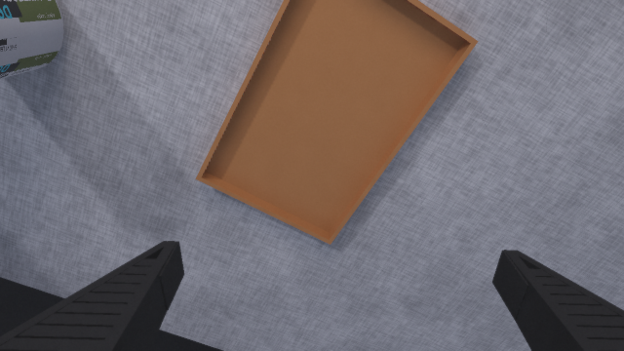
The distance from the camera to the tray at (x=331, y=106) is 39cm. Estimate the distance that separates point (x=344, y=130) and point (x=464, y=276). roughly 25.9cm
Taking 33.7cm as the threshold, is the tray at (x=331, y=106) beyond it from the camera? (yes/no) yes
